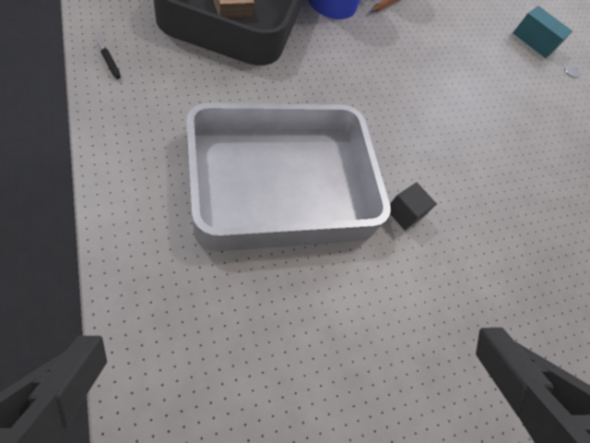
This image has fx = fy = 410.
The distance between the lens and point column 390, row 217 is 0.42 m.
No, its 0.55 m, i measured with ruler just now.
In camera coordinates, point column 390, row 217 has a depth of 0.55 m.
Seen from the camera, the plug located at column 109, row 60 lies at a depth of 0.56 m.
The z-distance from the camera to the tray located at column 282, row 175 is 0.54 m.
